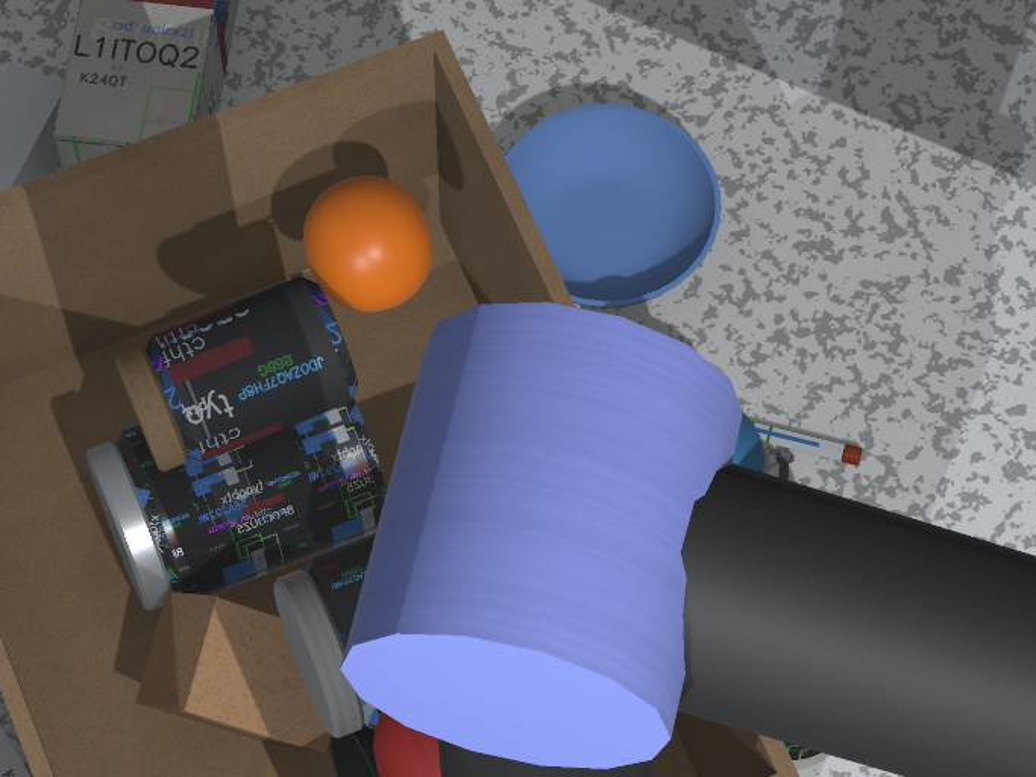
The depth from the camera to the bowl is 1.68 m.
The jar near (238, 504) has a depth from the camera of 1.54 m.
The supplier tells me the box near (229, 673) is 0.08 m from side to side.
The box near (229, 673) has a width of 0.08 m.
